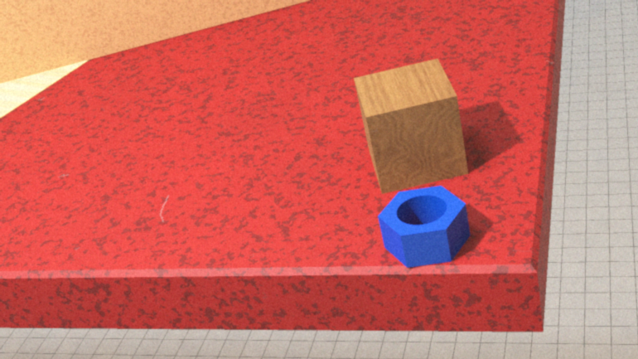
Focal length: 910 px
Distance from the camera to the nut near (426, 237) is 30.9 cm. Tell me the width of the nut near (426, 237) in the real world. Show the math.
Distance = 30.9 cm, as given
Edges: (381, 233), (467, 220)
Span in pixels = sqrt((467 - 381)^2 + (233 - 220)^2) = 87 px
Actual span = distance * span in pixels / focal length = 30.9 * 87 / 910 = 3.0 cm
